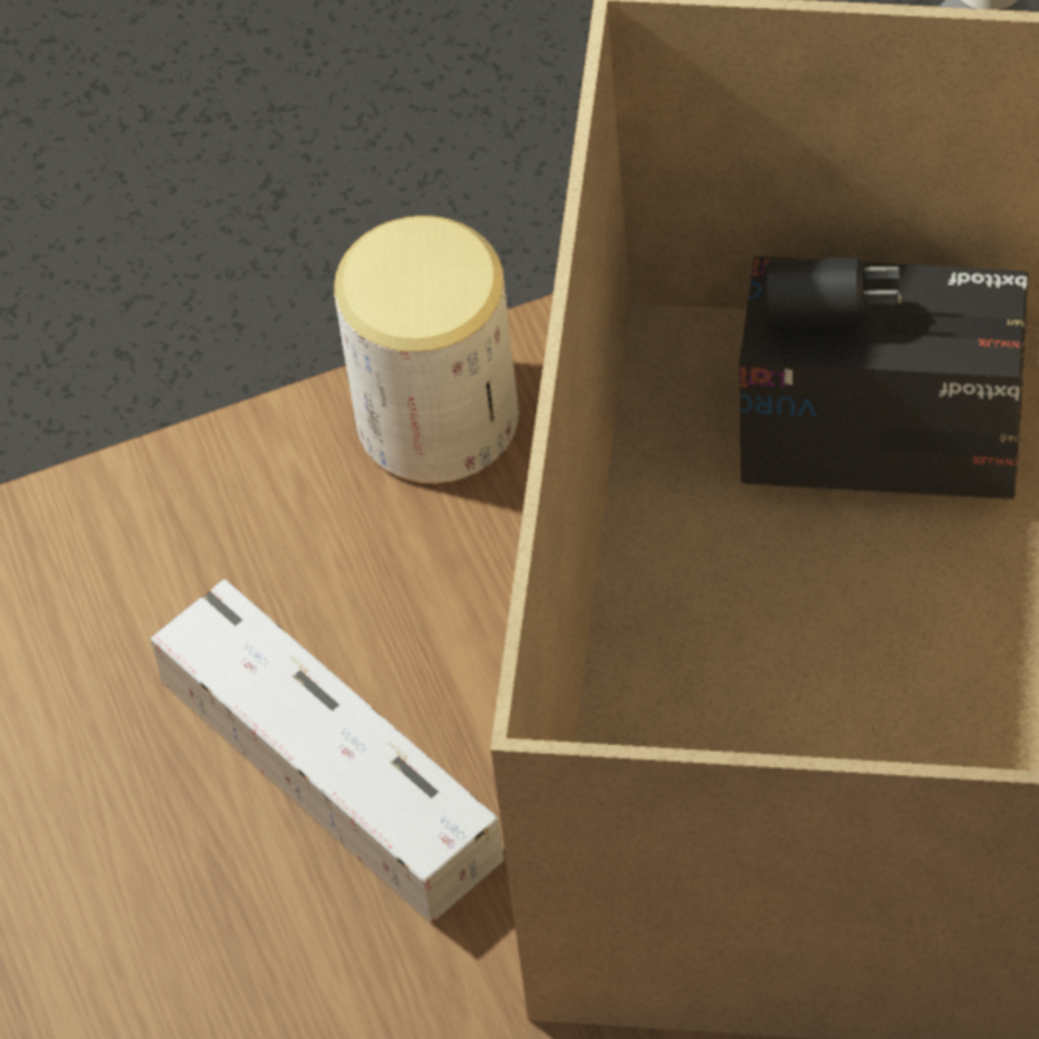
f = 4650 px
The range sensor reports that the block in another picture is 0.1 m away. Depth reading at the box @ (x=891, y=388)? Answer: It's 2.04 m away.
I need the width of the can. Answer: Around 0.07 m, I'd say.
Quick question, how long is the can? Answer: It's 0.13 m long.
